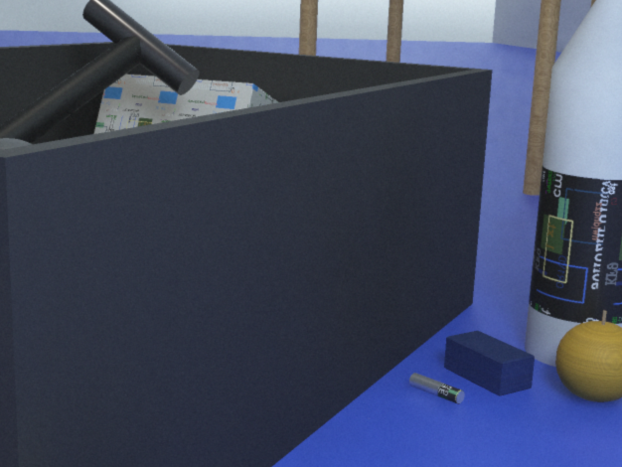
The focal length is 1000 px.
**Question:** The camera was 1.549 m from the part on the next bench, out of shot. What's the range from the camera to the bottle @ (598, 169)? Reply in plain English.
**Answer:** Estimated at 0.748 m.

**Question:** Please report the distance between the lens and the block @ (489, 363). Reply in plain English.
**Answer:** It's about 0.736 m away.

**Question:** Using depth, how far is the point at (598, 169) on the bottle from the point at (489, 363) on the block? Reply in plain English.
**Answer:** They're about 0.167 m apart.

